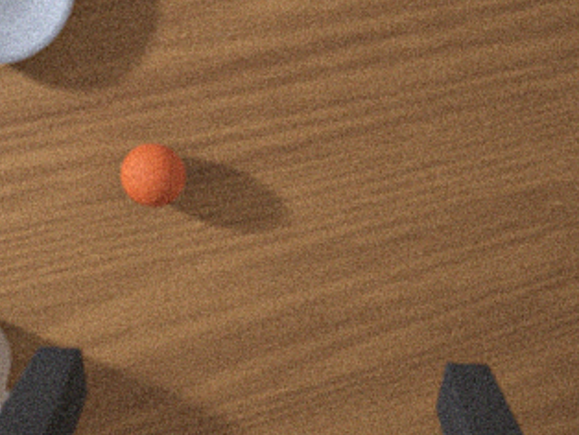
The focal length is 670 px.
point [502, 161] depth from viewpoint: 55.5 centimetres
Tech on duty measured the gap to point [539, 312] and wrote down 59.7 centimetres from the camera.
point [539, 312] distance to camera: 59.7 centimetres
